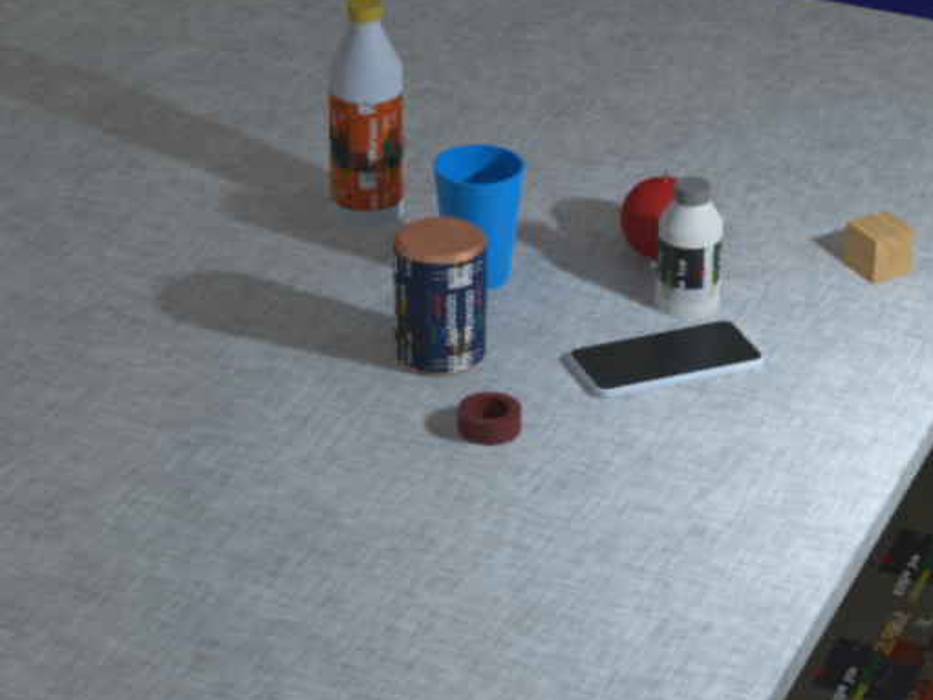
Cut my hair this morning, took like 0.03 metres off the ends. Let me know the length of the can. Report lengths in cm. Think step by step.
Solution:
Distance from the camera ~ 242.6 cm
Opposite edges: (439, 218), (439, 375)
Size in the image = 375 - 218 = 157 px
Focal length ~ 3030 px
Physical size = distance from the camera * size in the image / focal length = 242.6 * 157 / 3030 = 12.6 cm
